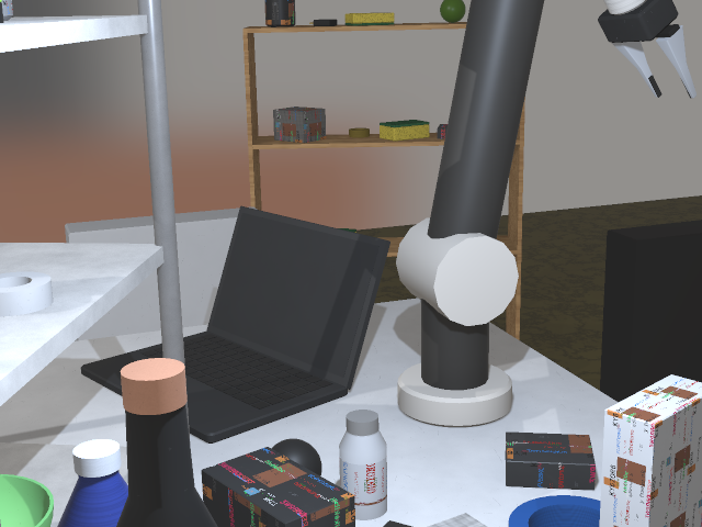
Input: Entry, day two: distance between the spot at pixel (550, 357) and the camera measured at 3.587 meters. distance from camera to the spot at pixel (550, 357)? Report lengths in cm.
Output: Depth: 358.7 centimeters.
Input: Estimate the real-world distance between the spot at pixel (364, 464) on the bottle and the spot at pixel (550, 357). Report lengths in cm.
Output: I get 275.4 centimeters.
